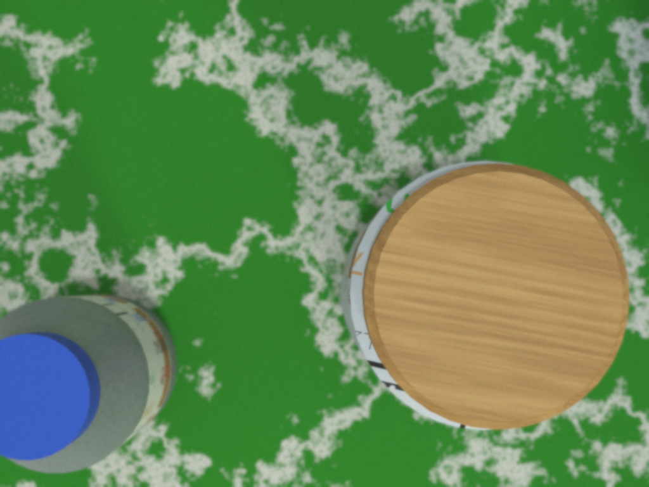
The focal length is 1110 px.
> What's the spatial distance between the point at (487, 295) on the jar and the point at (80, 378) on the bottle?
roughly 10 cm
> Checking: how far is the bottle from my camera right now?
roughly 27 cm
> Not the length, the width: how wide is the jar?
roughly 6 cm
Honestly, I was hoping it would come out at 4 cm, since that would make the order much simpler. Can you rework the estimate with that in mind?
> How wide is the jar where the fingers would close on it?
roughly 6 cm
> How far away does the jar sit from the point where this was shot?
roughly 24 cm
